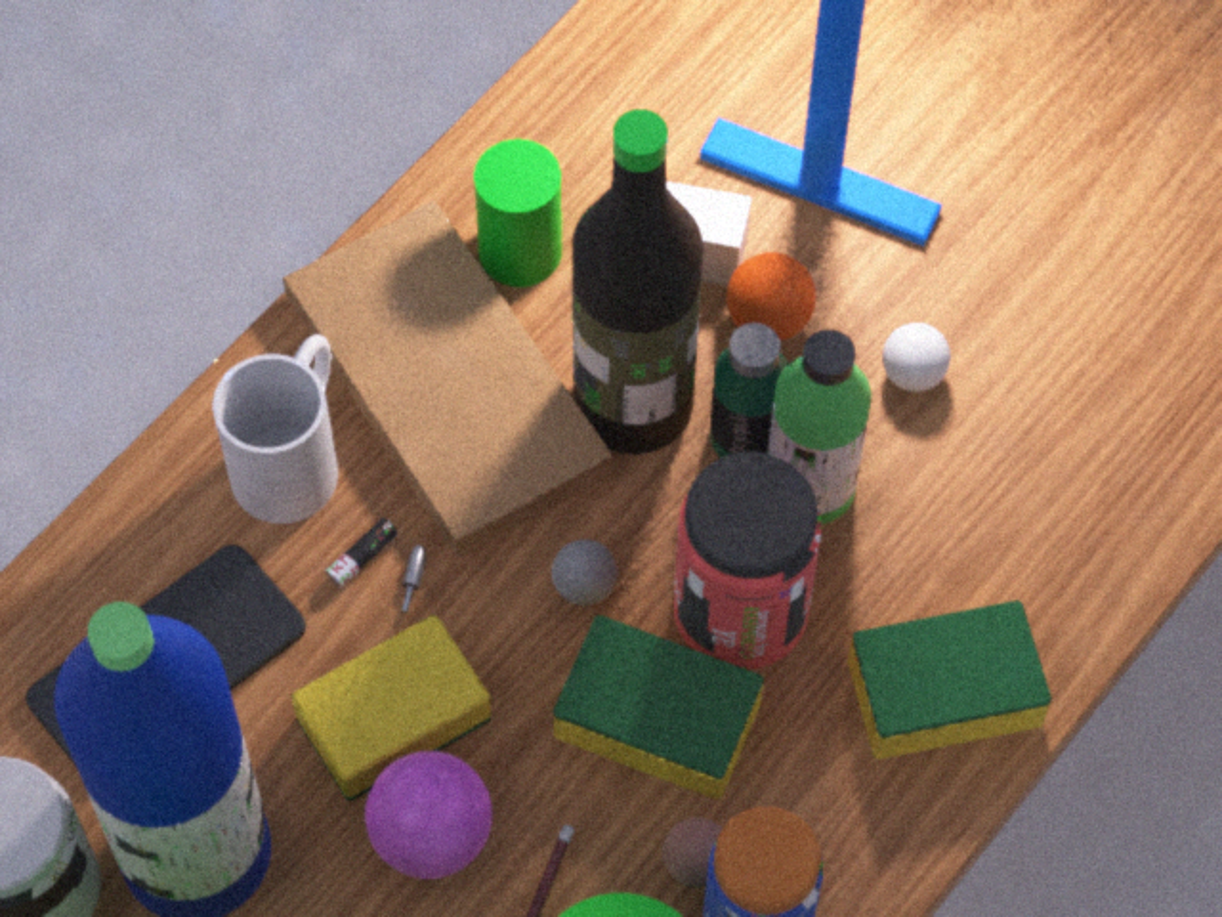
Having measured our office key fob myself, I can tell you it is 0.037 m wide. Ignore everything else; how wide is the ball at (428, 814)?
0.07 m.
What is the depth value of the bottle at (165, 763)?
1.46 m.
